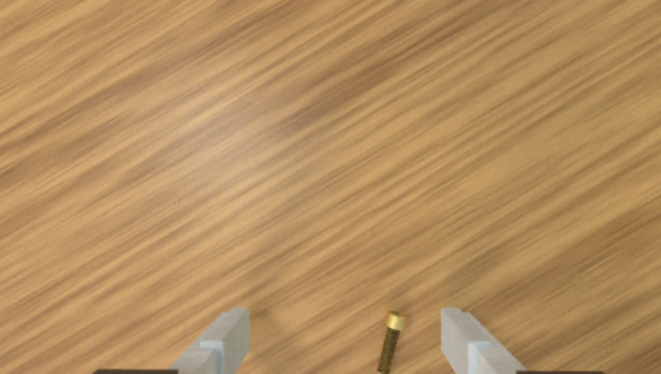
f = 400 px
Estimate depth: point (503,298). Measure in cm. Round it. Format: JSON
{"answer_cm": 15}
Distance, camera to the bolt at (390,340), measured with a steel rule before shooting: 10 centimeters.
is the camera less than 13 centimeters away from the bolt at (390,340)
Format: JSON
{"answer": true}
